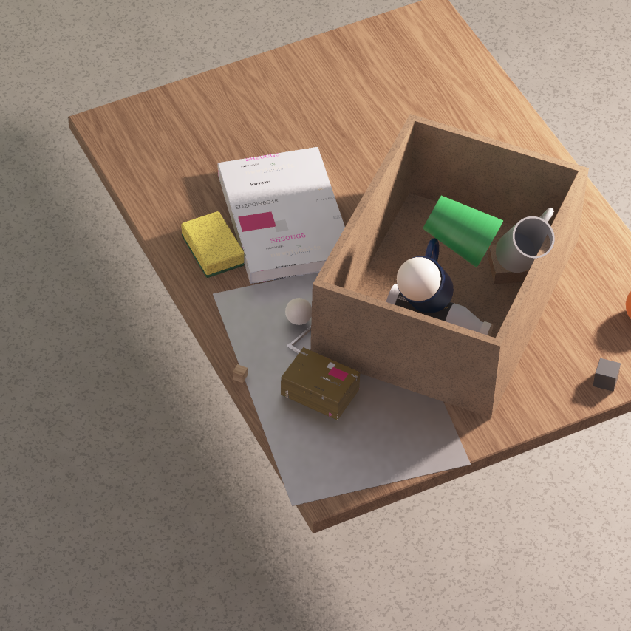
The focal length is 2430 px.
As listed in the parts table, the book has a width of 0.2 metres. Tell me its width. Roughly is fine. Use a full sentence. In reality, the book is 0.2 metres wide.
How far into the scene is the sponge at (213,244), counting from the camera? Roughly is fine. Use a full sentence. The sponge at (213,244) has a depth from the camera of 4.4 metres.
